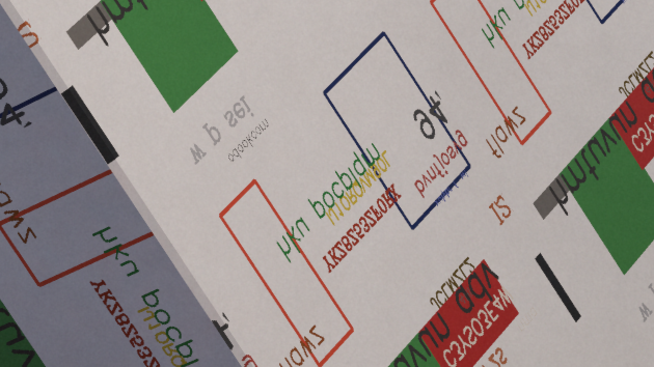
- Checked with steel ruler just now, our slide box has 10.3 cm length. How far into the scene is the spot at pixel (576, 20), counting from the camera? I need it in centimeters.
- Approximately 64 cm
